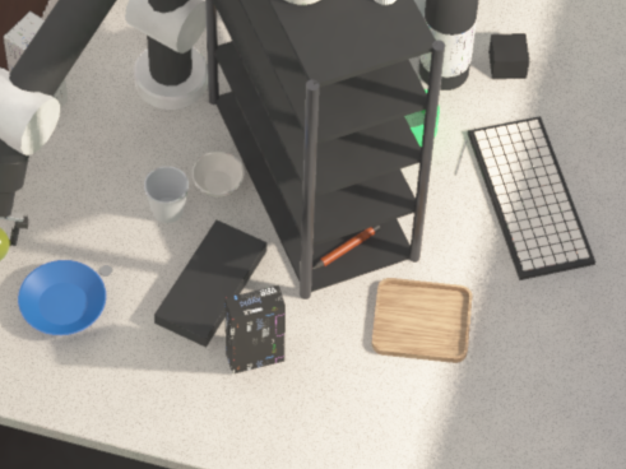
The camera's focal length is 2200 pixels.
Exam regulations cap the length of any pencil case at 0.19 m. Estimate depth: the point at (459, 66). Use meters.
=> 3.74
